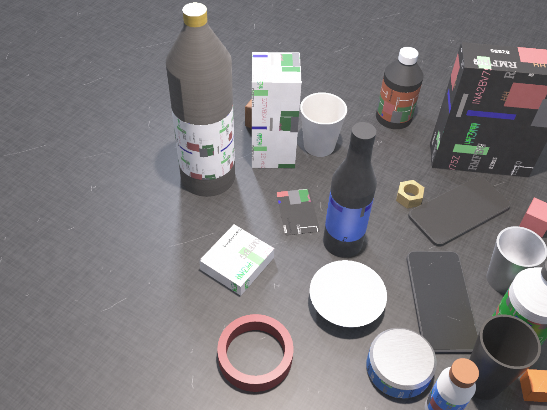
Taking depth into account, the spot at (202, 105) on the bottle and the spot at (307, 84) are 37 cm apart.
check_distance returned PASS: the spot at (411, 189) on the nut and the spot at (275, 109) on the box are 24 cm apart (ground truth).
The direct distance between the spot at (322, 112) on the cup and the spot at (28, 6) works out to 65 cm.
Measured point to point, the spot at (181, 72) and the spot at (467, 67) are 37 cm apart.
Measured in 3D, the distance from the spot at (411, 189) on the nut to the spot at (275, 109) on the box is 24 cm.
